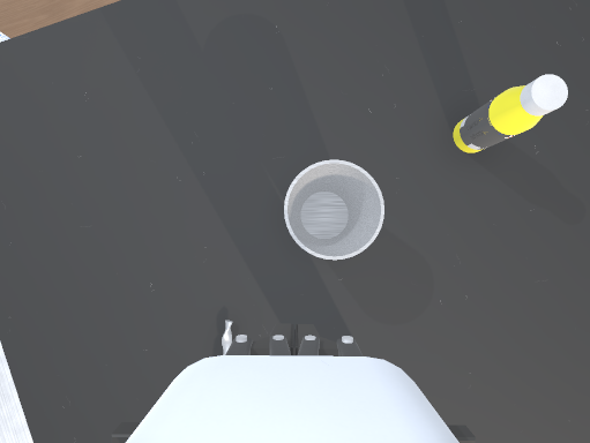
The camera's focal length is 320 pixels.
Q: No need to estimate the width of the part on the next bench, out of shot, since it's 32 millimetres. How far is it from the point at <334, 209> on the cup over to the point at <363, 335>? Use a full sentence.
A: In the real scene, the point at <334, 209> on the cup and the point at <363, 335> are separated by 150 millimetres, point to point.
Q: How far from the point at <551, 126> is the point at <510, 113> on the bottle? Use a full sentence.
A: The Euclidean distance from the point at <510, 113> on the bottle to the point at <551, 126> measures 145 millimetres.
